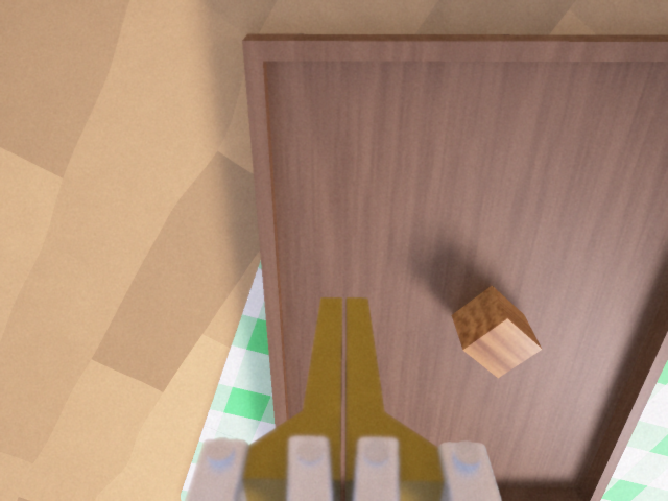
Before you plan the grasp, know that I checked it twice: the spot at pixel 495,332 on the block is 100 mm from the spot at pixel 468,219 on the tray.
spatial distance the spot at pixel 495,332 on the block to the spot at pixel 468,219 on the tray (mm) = 100
